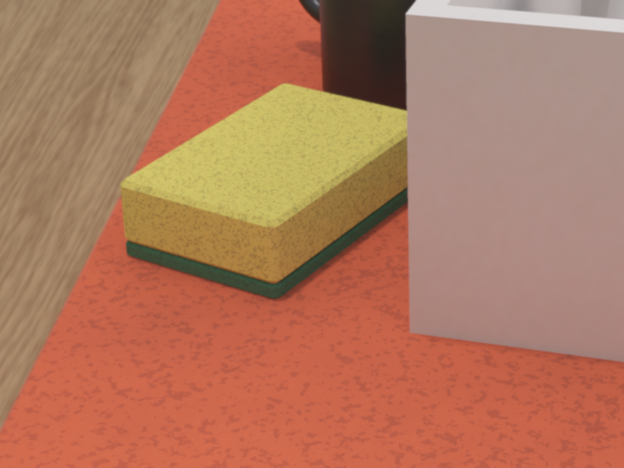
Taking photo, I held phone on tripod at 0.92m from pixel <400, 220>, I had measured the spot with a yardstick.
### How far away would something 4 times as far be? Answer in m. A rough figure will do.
3.68m

